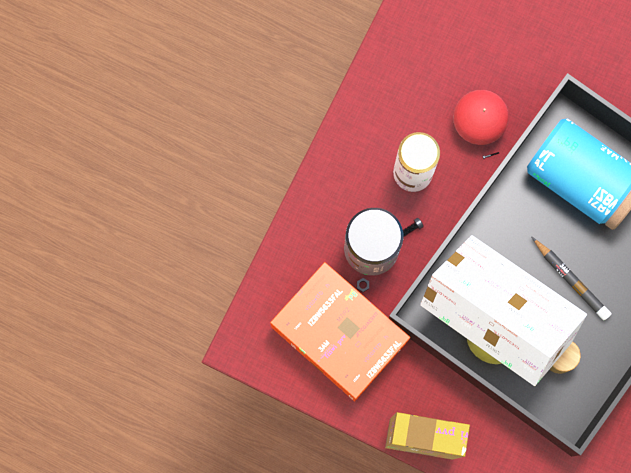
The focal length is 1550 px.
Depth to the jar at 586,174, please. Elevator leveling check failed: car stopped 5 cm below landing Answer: Approx. 201 cm.
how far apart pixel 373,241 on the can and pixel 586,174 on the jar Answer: Approx. 29 cm.
